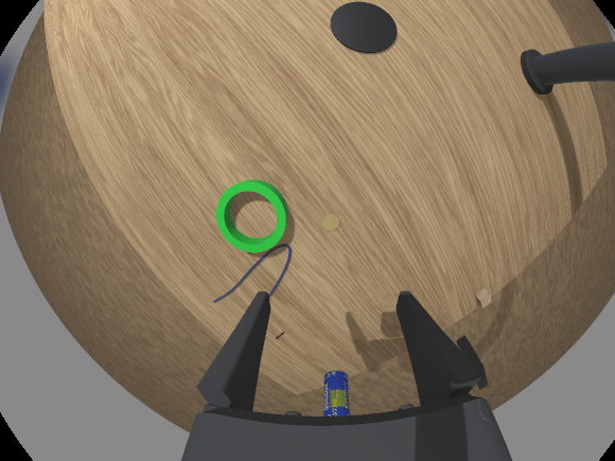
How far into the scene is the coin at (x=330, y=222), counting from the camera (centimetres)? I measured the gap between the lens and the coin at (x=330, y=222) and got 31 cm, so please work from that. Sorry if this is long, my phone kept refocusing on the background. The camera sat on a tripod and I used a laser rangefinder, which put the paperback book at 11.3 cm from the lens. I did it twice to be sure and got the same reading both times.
31 cm
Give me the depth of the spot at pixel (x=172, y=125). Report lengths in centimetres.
27.5 cm
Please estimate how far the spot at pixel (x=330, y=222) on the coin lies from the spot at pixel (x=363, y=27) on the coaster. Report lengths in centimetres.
28.4 cm
